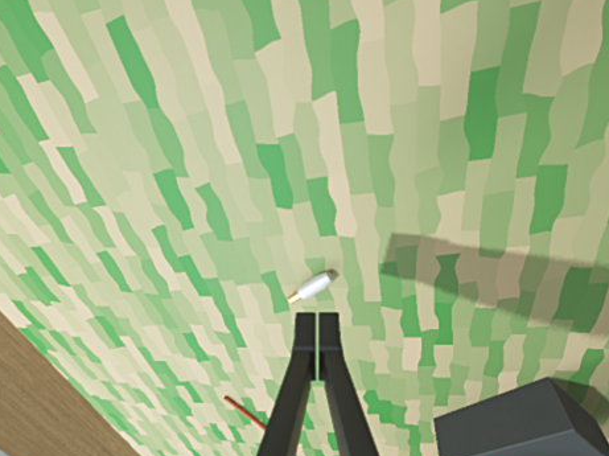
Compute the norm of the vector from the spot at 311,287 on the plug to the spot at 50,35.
~169 millimeters
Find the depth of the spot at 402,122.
Estimated at 140 millimeters.
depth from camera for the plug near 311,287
Its depth is about 181 millimeters.
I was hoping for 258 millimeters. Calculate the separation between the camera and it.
181 millimeters.
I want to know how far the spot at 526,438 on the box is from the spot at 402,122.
About 198 millimeters apart.
